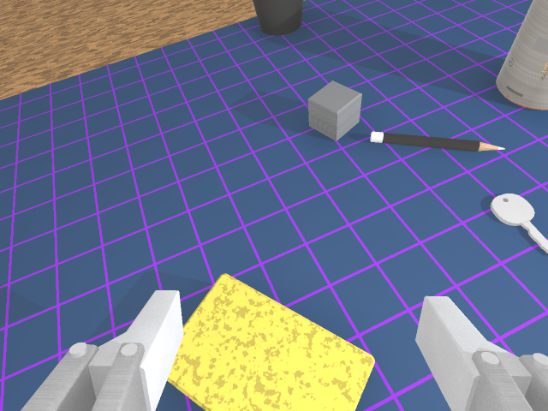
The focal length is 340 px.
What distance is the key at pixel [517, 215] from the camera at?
around 26.4 cm

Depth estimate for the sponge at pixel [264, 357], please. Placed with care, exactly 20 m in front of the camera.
About 20.2 cm, going by the photo. Is 20 m a typo?

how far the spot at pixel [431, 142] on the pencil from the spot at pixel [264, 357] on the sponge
around 23.8 cm

